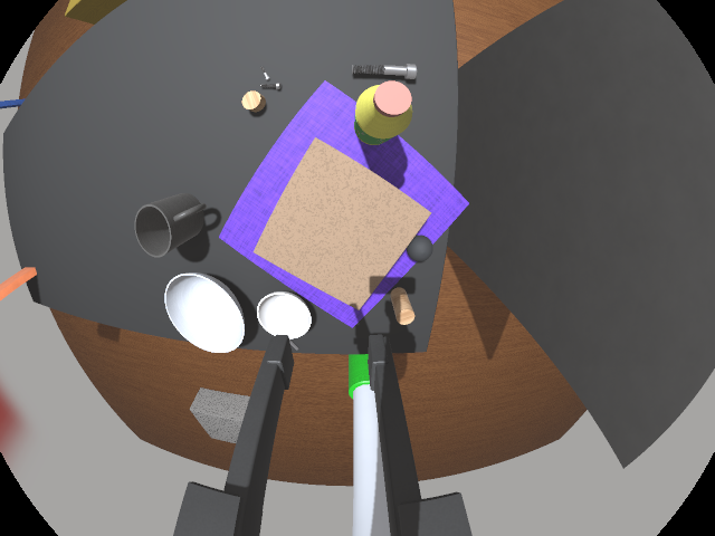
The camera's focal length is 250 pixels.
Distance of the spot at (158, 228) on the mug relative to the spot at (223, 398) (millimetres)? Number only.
2156
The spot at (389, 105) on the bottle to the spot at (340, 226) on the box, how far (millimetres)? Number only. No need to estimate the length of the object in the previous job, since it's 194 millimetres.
196
